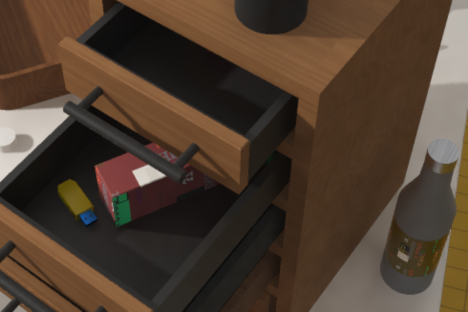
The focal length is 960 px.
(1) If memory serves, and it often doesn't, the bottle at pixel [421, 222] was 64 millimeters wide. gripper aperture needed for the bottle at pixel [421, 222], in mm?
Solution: 58 millimeters
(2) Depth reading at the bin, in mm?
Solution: 1407 millimeters
